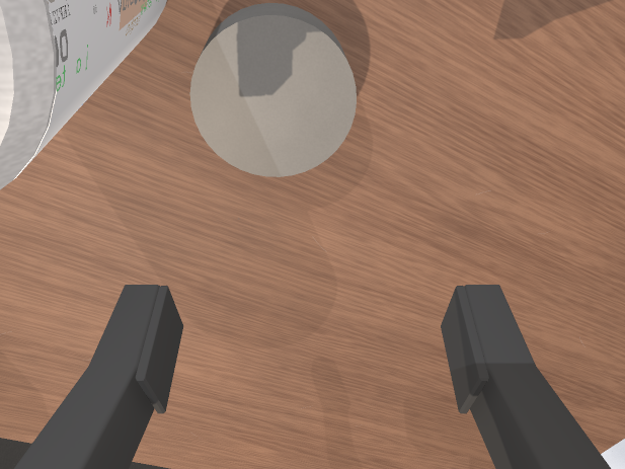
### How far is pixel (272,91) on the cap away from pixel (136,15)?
5.5 centimetres

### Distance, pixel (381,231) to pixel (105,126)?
13 centimetres

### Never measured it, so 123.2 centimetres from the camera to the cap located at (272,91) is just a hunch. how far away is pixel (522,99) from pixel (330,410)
22.3 centimetres

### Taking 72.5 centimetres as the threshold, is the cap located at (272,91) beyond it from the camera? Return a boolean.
false

